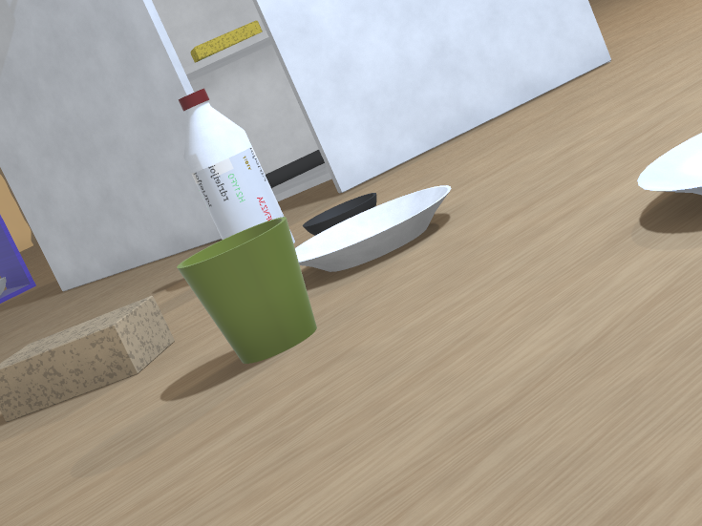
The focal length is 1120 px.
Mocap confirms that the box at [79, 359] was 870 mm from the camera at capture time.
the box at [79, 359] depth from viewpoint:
870 mm
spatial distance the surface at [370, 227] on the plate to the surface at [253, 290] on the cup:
303 mm
